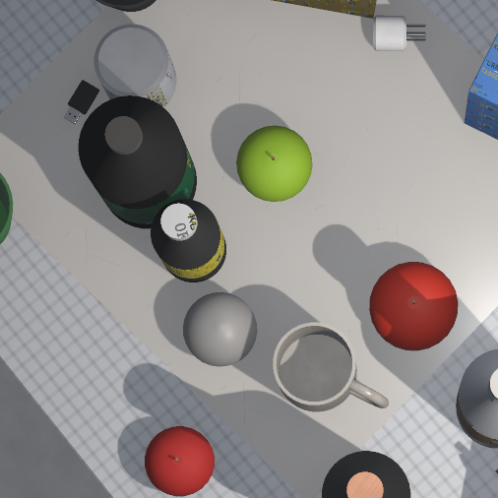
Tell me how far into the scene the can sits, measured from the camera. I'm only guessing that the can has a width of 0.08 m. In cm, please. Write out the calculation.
Physical size ≈ 7.2 cm
Edge pixels: (95, 57), (174, 69)
Size in pixels = √((174 − 95)² + (69 − 57)²) = 80 px
Focal length ≈ 3600 px
Depth = focal length × physical size / size in pixels = 3600 × 7.2 / 80 = 324.0 cm
